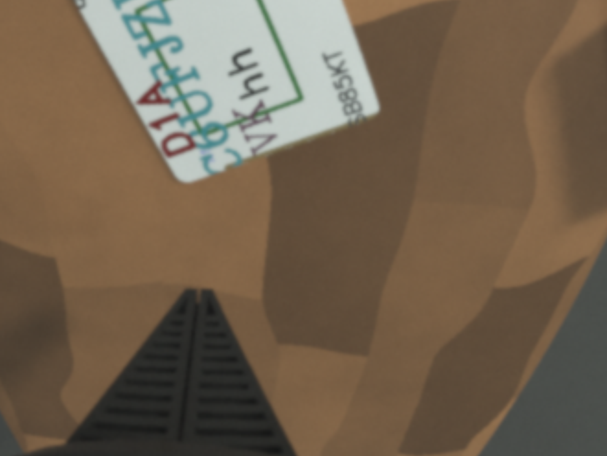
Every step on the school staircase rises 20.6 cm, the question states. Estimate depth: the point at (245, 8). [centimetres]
approx. 11.4 cm

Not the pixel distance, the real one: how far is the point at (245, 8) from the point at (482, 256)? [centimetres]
approx. 10.4 cm

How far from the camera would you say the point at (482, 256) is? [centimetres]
approx. 16.9 cm

